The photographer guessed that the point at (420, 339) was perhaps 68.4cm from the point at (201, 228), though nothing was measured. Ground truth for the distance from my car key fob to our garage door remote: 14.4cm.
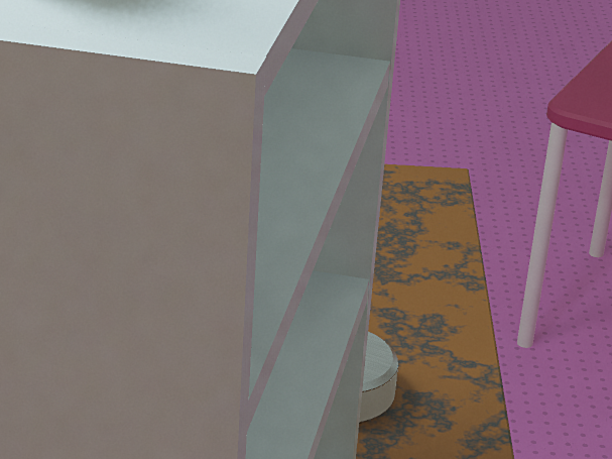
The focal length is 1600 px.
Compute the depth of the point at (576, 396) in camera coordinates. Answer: ~273.8cm
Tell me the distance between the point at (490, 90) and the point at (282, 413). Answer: ~302.7cm
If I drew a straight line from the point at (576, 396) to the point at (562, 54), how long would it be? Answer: ~149.3cm
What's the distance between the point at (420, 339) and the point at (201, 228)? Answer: ~68cm
